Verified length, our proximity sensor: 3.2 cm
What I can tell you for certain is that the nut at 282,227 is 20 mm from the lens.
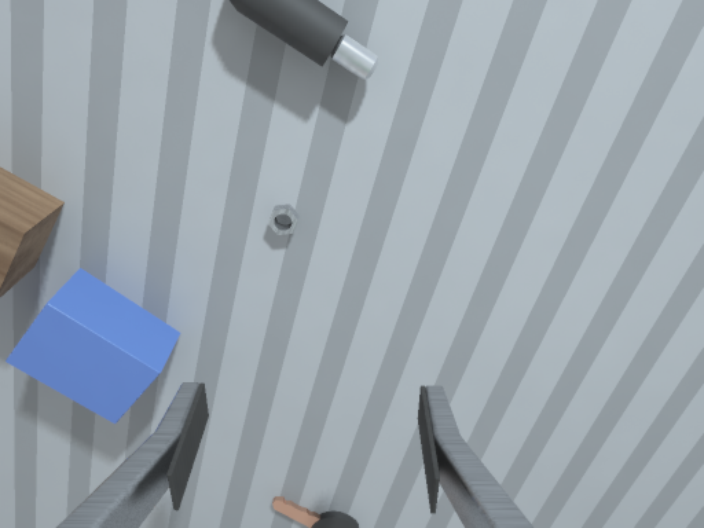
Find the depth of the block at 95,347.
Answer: 20 cm.
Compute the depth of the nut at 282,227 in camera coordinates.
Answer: About 20.4 cm, going by the photo. Is 20 mm a typo?
